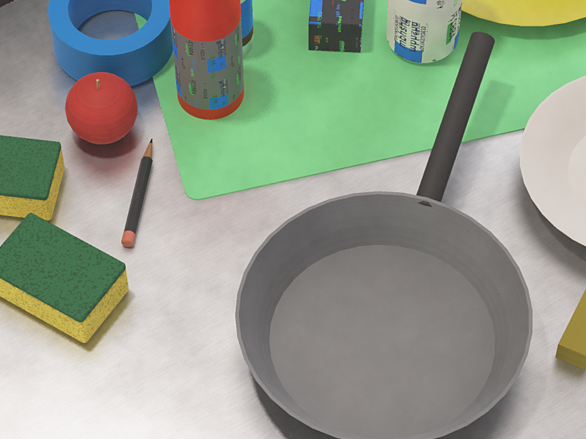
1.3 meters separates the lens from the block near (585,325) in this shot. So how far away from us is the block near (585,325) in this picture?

1.3 meters

